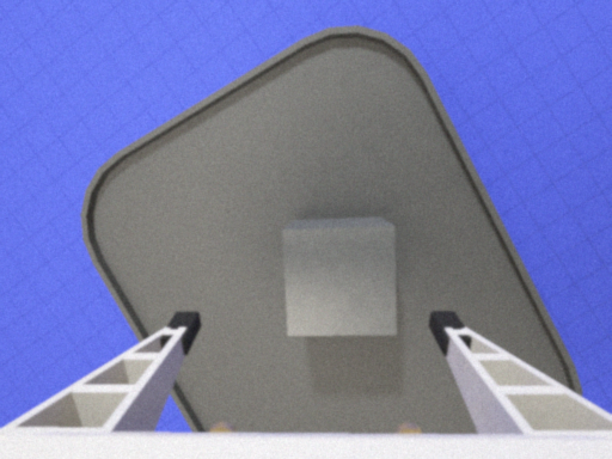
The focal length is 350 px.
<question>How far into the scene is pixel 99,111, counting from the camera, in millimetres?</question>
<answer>About 236mm.</answer>
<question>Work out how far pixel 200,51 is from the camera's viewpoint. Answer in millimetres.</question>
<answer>About 226mm.</answer>
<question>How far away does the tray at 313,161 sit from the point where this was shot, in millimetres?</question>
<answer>About 226mm.</answer>
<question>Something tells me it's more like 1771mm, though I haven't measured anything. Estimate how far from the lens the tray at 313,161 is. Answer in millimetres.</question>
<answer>About 226mm.</answer>
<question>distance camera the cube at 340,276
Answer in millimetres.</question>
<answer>About 176mm.</answer>
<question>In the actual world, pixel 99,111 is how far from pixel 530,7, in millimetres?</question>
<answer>About 278mm.</answer>
